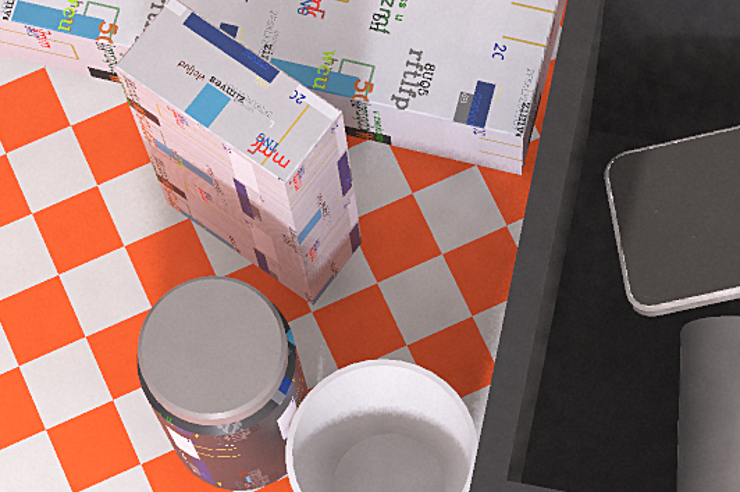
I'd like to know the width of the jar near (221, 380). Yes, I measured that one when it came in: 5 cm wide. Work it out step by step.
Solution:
Real span: about 5.0 cm, as given
There's nothing to calculate: the width is 5.0 cm.
